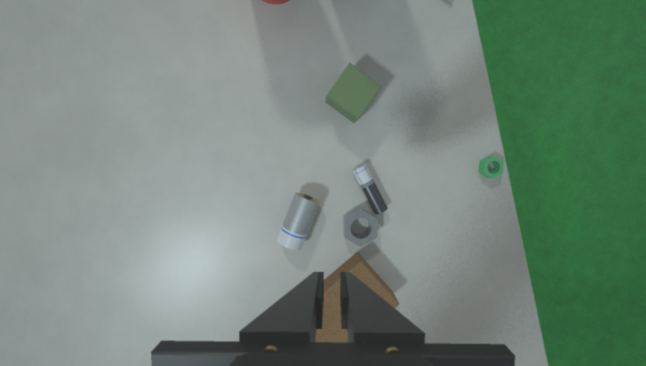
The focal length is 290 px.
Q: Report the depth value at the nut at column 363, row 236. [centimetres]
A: 29.1
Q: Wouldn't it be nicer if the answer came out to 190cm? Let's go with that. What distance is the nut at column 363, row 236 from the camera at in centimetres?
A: 29.1
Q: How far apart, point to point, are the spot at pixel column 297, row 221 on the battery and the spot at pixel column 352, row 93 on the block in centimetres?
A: 12.5
